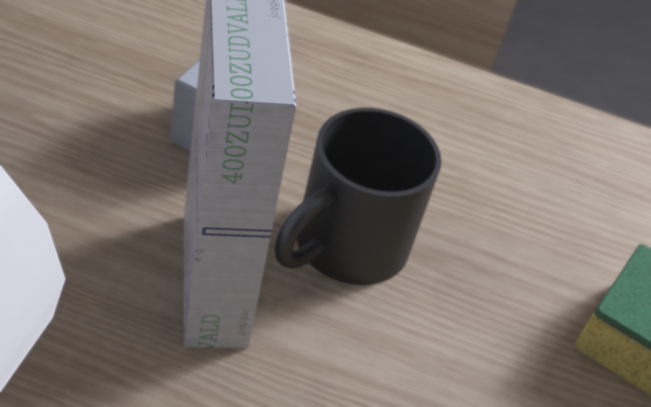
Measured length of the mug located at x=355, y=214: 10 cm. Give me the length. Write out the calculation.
Physical size: about 10.0 cm (your figure)
So the length is 10.0 cm.
